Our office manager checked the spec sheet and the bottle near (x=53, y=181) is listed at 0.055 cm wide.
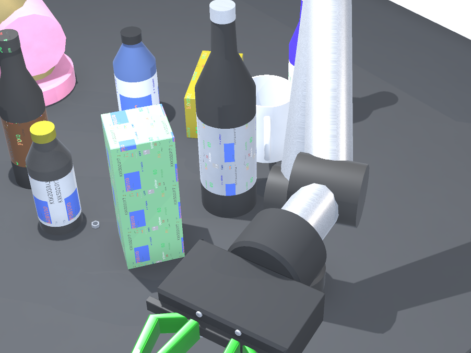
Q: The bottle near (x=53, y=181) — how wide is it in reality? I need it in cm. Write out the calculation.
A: 0.055 cm can't be right, so I'll go by the picture.
Depth ~ 105.9 cm
Edge pixels: (30, 182), (74, 172)
Apparent span = sqrt((74 - 30)**2 + (182 - 172)**2) = 45 px
Focal length ~ 840 px
Actual span = depth * apparent span / focal length = 105.9 * 45 / 840 = 5.7 cm
